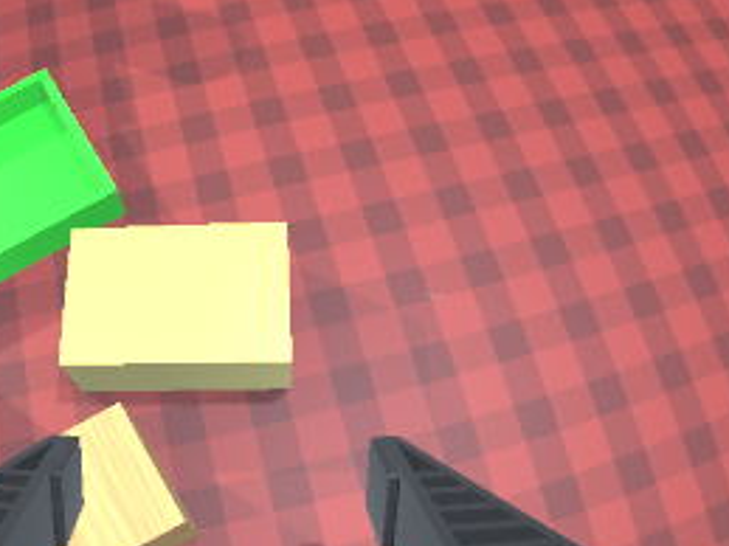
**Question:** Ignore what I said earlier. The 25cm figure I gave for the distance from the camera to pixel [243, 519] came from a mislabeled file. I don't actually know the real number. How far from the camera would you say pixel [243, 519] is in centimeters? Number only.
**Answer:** 22.4

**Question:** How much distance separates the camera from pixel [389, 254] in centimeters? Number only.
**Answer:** 26.6

